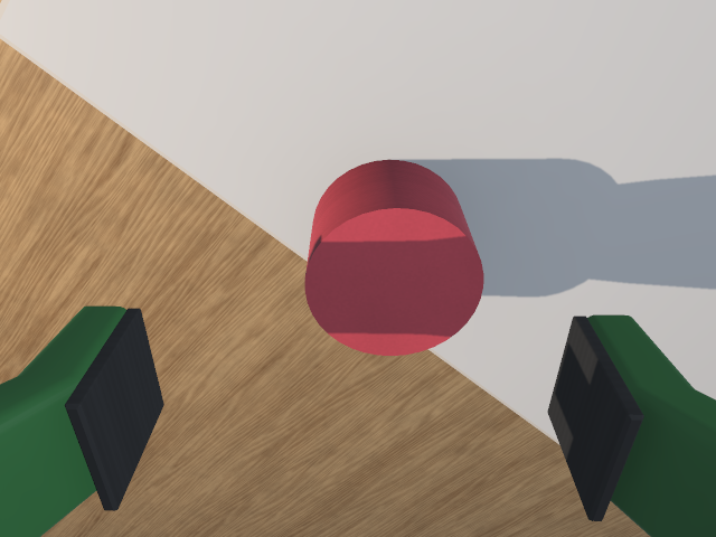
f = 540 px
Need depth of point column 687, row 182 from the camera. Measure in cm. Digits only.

13.5

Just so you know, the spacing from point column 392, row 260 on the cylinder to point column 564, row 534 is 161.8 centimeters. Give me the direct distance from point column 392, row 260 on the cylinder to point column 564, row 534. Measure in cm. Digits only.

161.8

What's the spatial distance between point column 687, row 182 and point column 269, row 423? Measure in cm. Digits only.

117.5

